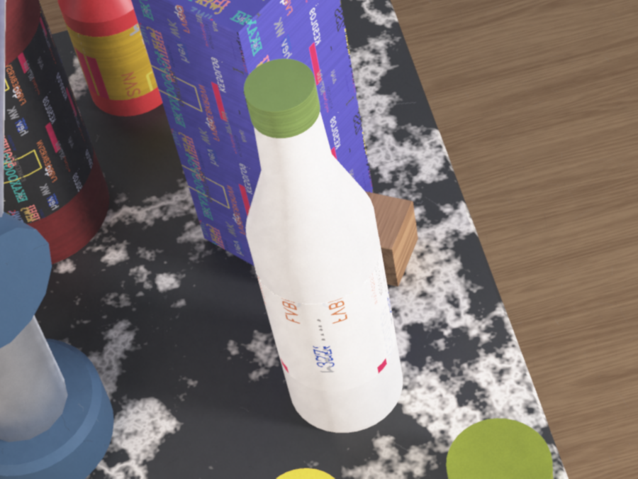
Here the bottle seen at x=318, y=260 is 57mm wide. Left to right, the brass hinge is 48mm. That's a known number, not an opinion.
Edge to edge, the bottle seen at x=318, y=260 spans 57mm.
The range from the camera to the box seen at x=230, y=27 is 719mm.
